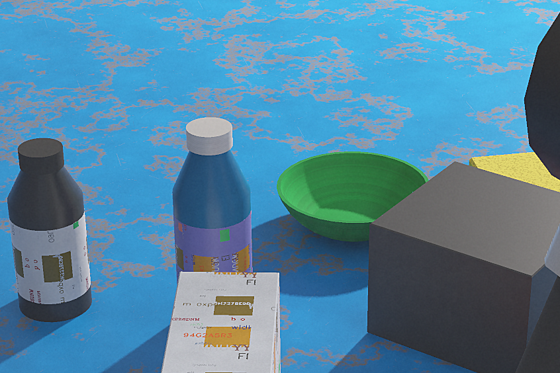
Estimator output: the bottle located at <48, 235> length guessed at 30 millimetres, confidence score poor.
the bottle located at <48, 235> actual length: 130 millimetres
